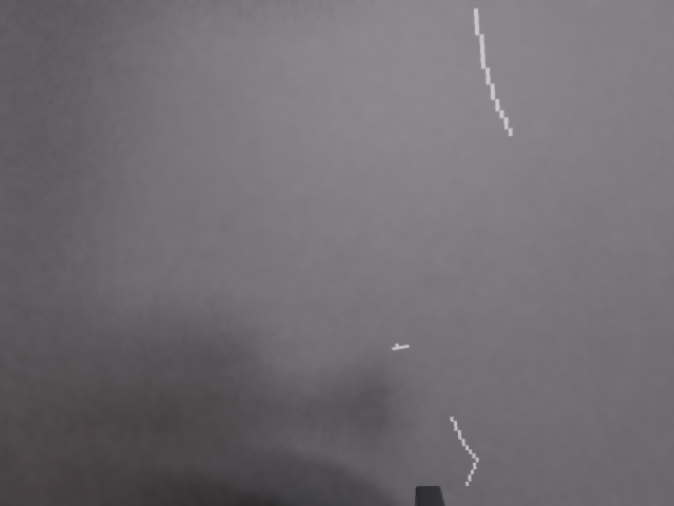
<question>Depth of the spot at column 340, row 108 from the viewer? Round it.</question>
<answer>0.12 metres</answer>
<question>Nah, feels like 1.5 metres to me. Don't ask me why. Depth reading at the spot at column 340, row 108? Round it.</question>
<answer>0.12 metres</answer>
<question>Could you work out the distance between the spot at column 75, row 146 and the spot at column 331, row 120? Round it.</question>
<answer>0.05 metres</answer>
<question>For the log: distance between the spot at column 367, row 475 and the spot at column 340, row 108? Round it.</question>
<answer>0.09 metres</answer>
